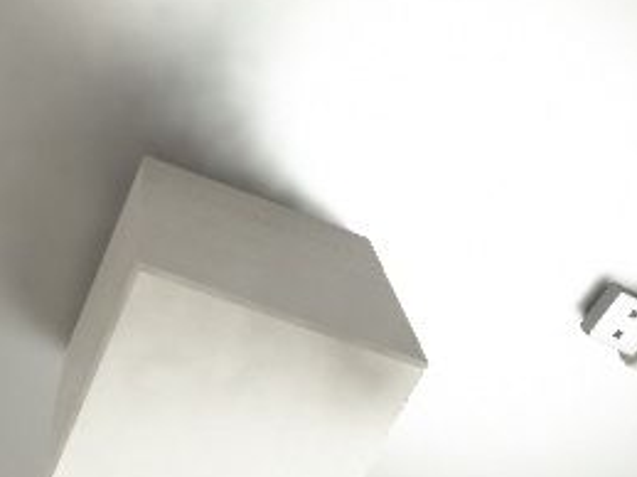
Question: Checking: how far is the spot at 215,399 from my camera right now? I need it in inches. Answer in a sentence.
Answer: The depth of the spot at 215,399 is 5.7 in.

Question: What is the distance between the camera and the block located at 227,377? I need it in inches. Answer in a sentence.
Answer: Measured from the camera, the block located at 227,377 is 5.6 in away.

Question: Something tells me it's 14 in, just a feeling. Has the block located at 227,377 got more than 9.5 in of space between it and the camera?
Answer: No.

